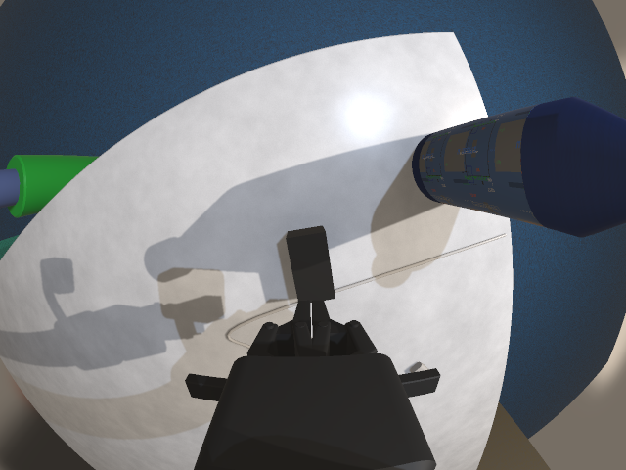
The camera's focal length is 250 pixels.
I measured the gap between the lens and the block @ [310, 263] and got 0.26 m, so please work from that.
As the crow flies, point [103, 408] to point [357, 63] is 0.87 m.
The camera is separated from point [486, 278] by 0.32 m.
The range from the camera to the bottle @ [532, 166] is 0.1 m.
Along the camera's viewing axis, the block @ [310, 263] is 0.26 m out.
